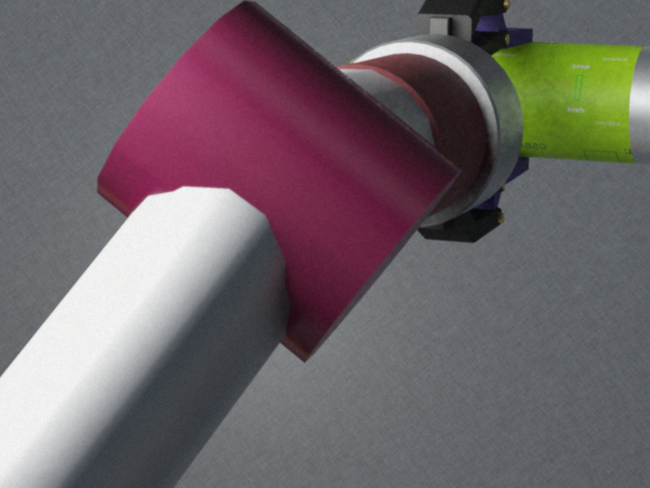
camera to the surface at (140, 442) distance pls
55.9 cm
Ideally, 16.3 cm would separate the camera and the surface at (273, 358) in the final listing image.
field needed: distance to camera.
181.1 cm
